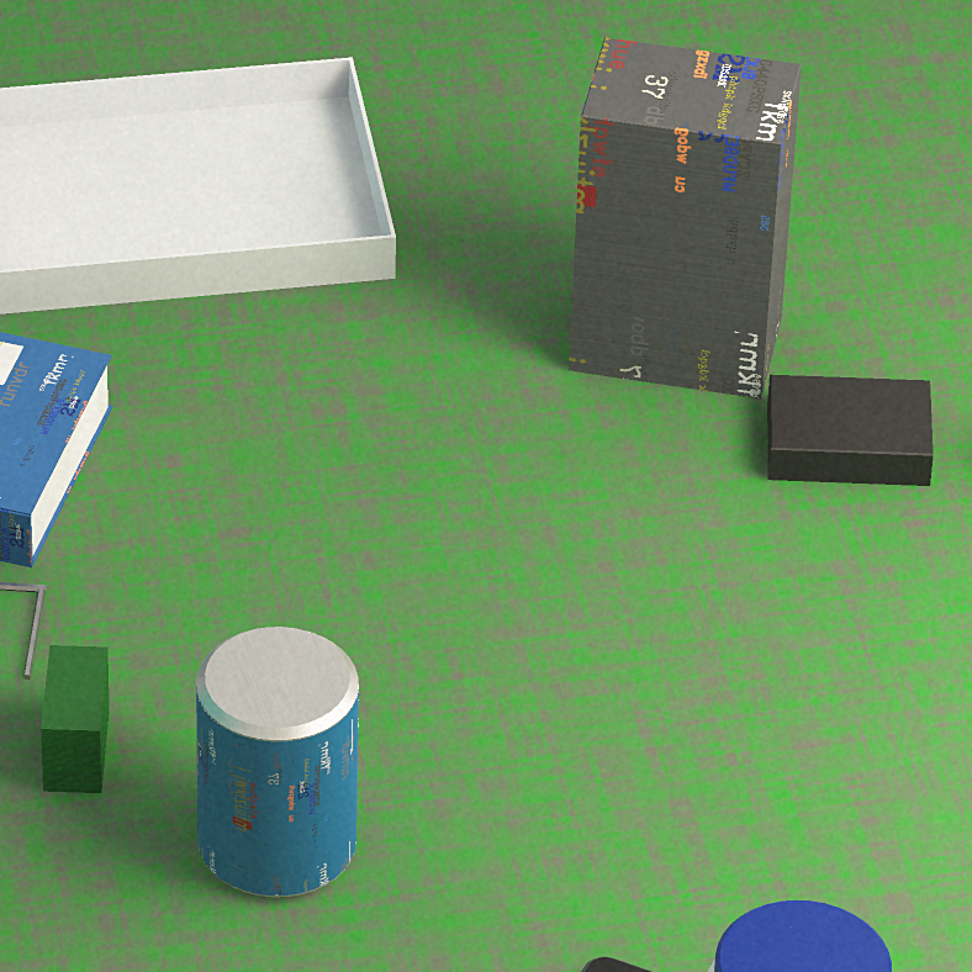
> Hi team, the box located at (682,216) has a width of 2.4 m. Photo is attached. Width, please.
I think there's been a mix-up: it looks like 0.1 m, not 2.4 m.
